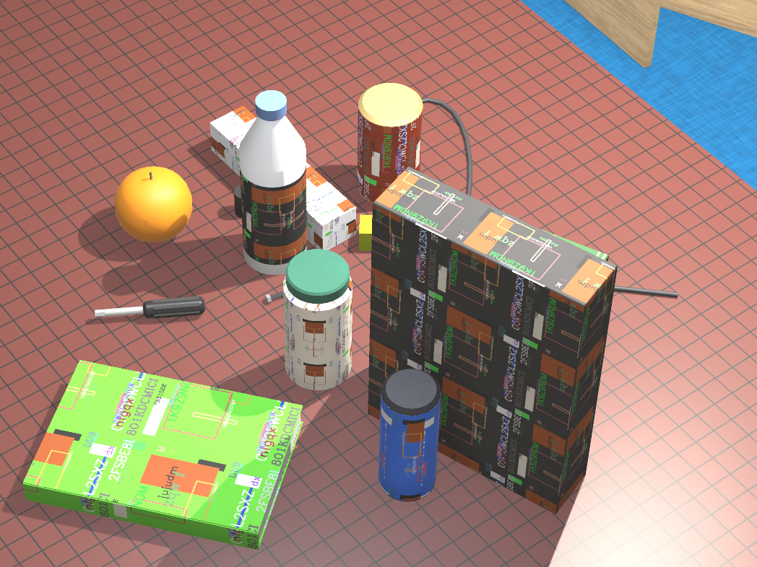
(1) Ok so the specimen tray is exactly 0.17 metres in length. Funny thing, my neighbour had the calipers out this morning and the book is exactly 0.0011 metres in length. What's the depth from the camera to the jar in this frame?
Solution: 1.82 metres
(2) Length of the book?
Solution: That 0.0011 metres doesn't fit this picture. I'd estimate 0.23 metres.
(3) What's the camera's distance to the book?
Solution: 1.81 metres
